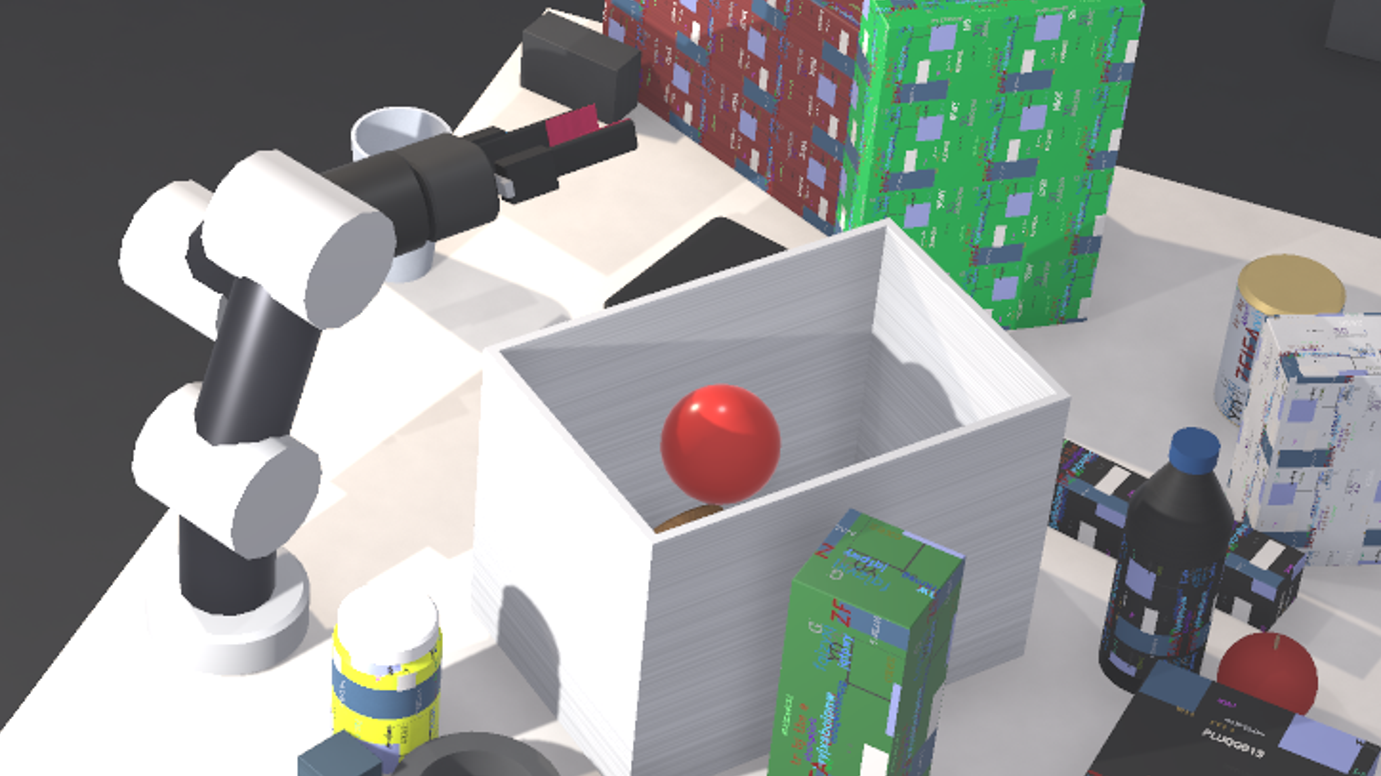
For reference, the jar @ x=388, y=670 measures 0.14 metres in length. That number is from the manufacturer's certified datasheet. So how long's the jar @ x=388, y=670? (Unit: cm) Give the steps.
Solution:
Real span ≈ 14.0 cm (from the question)
So the length is 14.0 cm.
